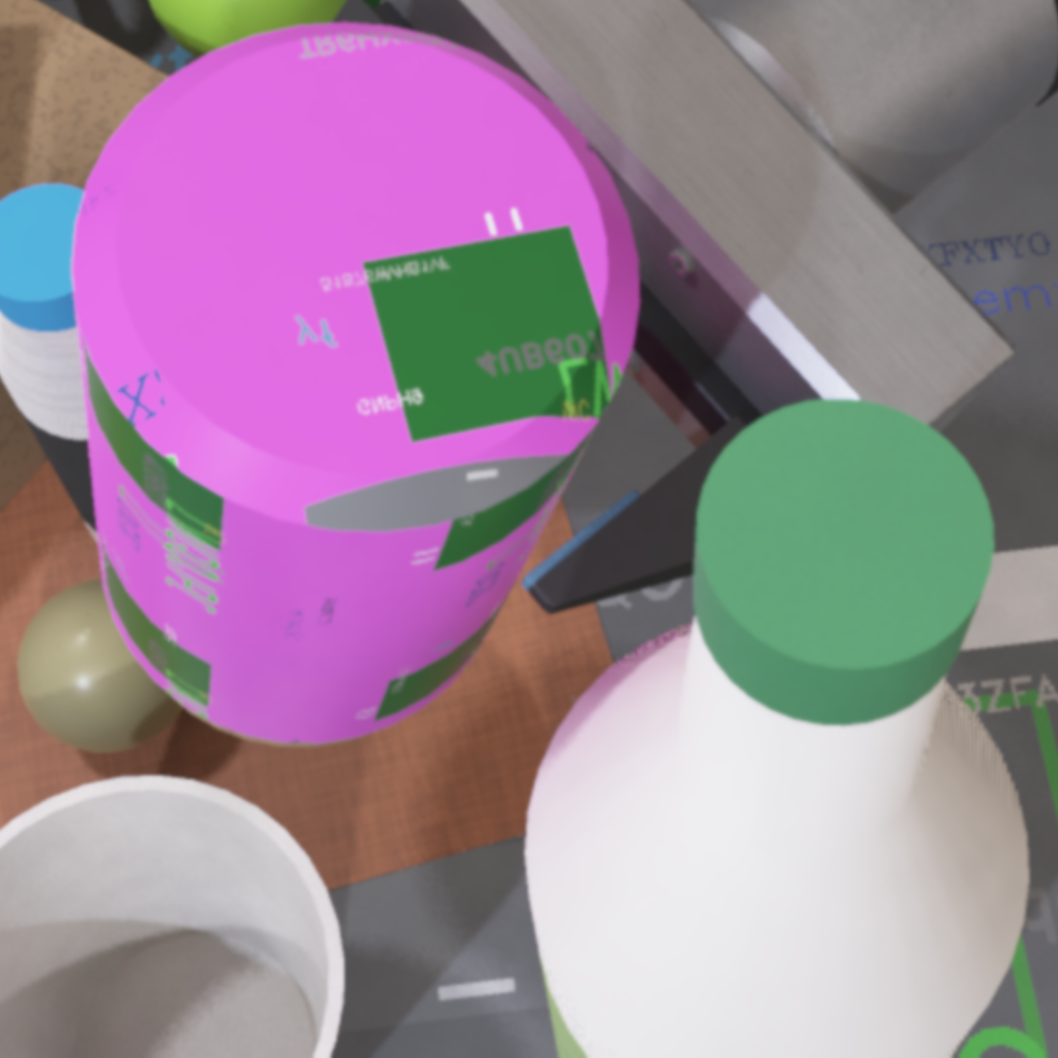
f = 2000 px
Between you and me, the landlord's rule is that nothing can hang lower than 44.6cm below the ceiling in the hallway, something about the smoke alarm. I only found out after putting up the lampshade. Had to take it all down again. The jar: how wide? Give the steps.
Distance from the camera ~ 28.6 cm
Endpoints: (85, 407), (629, 354)
Size in pixels = sqrt((629 - 85)**2 + (407 - 354)**2) = 547 px
Real size = distance from the camera * size in pixels / focal length = 28.6 * 547 / 2000 = 7.8 cm
